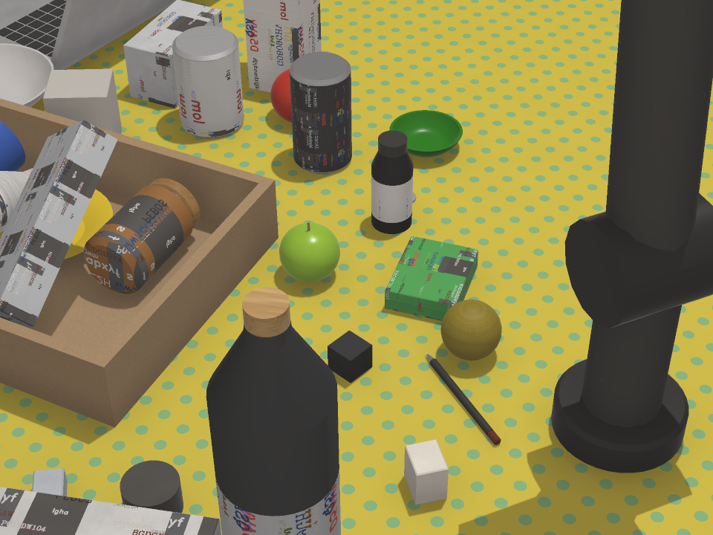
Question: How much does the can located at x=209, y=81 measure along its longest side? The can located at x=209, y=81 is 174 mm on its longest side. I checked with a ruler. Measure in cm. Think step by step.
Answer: Real span: about 17.4 cm (given)
So the length is 17.4 cm.
